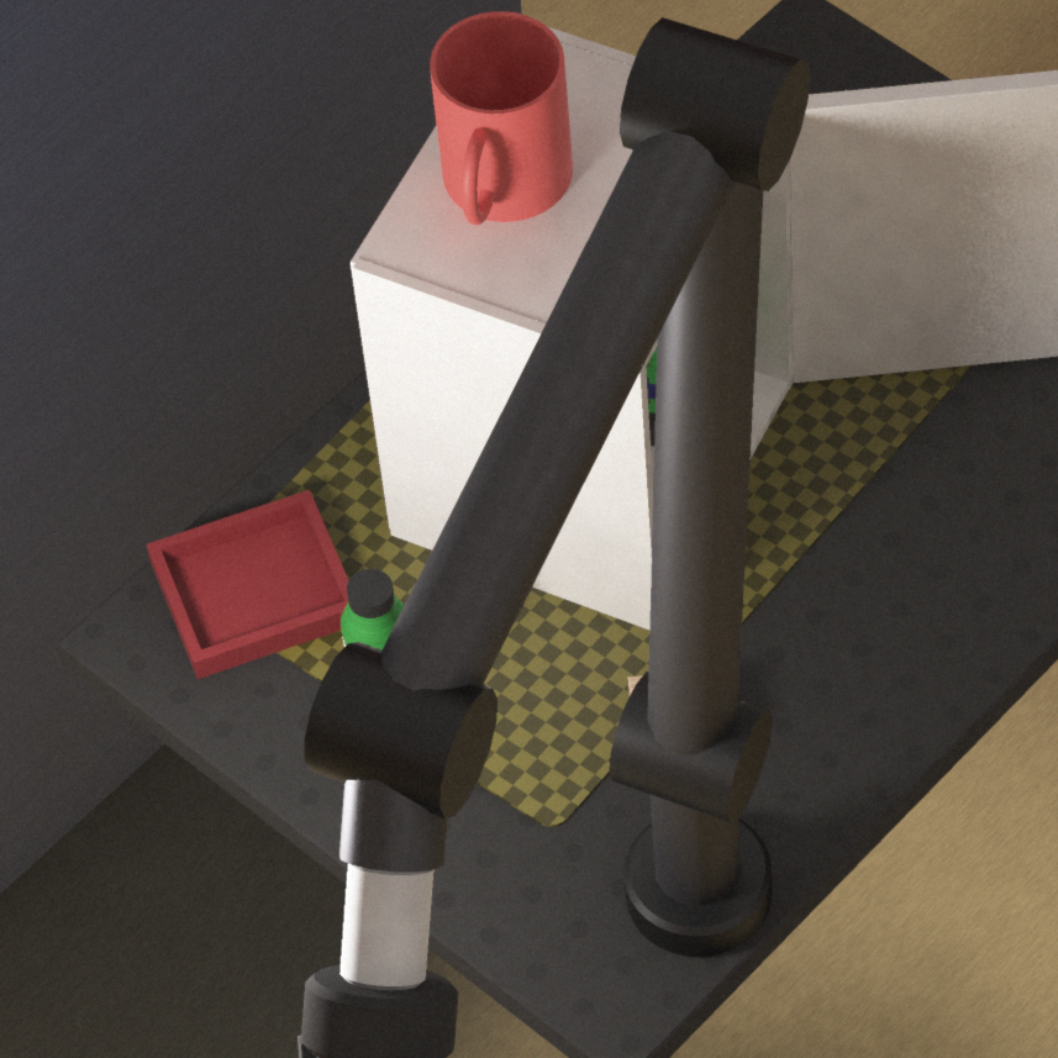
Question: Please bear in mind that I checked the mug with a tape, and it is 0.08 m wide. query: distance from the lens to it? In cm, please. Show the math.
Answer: Real size ≈ 8.0 cm (as stated)
Endpoints: (437, 124), (568, 109)
Size in the image = √((568 - 437)² + (124 - 109)²) = 132 px
Focal length ≈ 4460 px
Depth = focal length · real size / size in the image = 4460 · 8.0 / 132 = 270.3 cm
